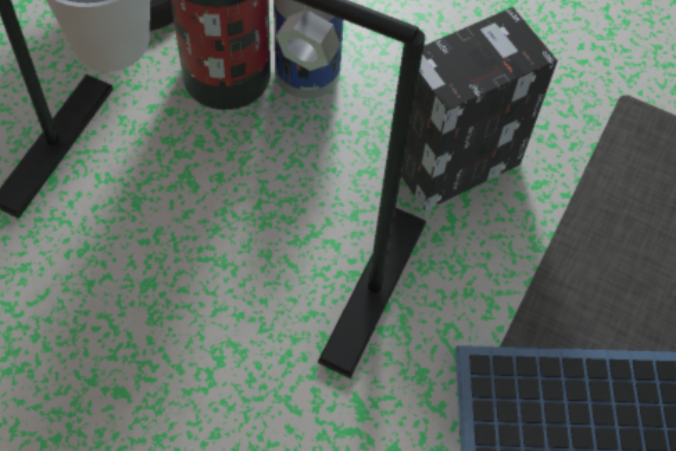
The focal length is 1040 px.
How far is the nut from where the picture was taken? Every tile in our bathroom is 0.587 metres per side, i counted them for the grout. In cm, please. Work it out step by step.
True span ≈ 3.5 cm
Endpoints: (283, 25), (333, 55)
Apparent span = sqrt((333 - 283)^2 + (55 - 25)^2) = 58 px
Depth = focal length * true span / apparent span = 1040 * 3.5 / 58 = 62.8 cm
